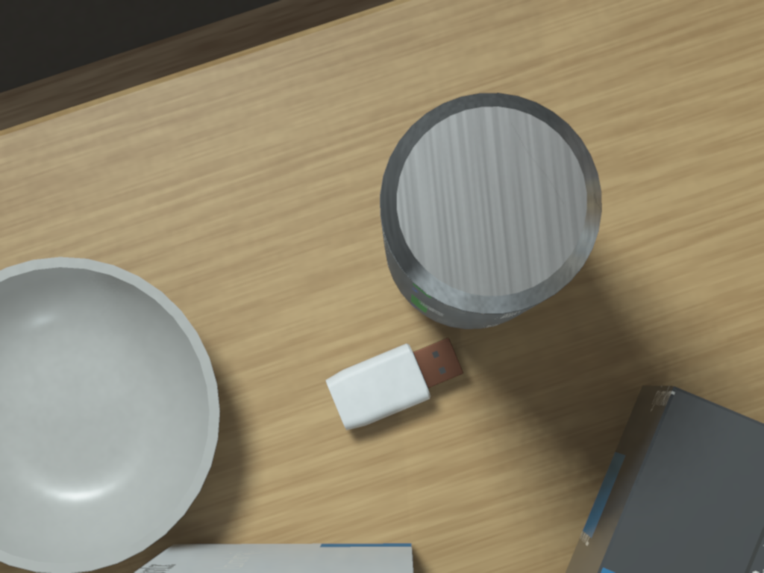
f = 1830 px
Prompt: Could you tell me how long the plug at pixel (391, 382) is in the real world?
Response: 0.04 m

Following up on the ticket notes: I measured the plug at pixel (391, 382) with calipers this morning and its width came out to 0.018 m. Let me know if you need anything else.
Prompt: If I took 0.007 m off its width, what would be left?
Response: 0.011 m

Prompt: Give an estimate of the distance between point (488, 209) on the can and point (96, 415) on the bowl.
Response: 0.182 m

